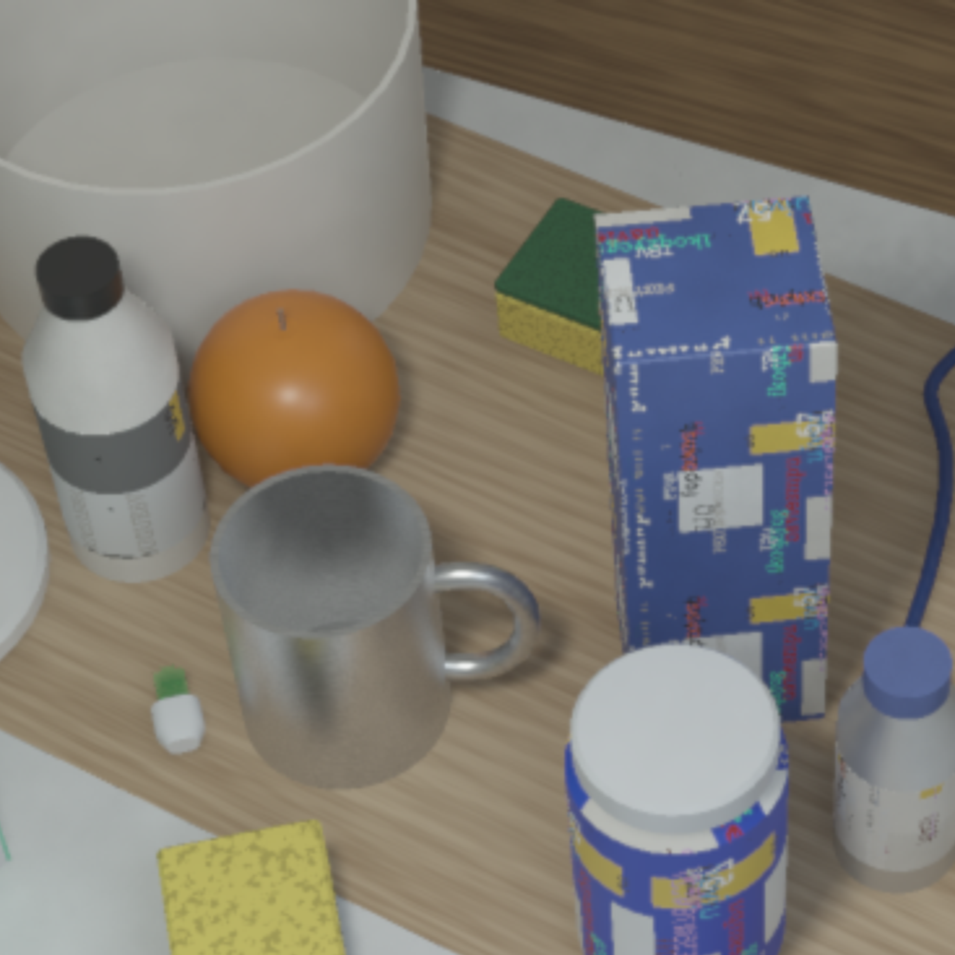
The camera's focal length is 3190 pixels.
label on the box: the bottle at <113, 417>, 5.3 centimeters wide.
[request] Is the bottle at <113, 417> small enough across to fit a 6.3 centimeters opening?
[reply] Yes.
